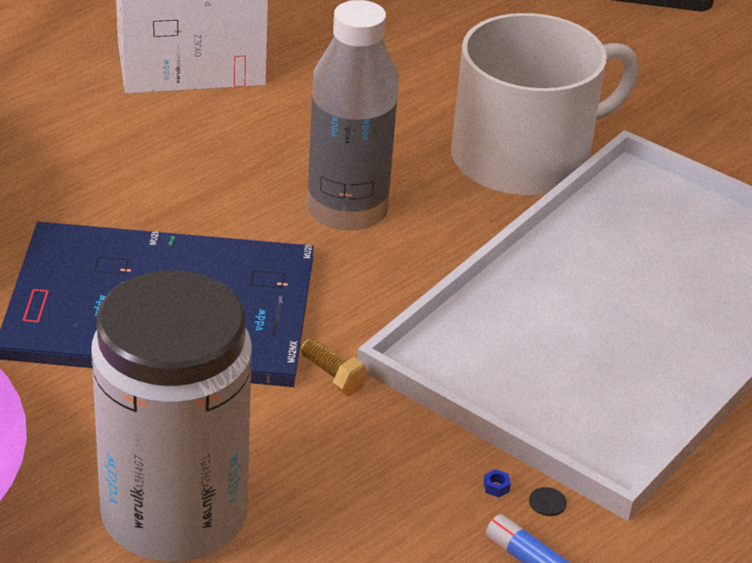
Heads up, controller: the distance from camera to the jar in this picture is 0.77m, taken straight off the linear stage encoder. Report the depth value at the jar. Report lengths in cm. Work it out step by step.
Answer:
Distance ≈ 77.0 cm (given)
Answer: 77.0 cm
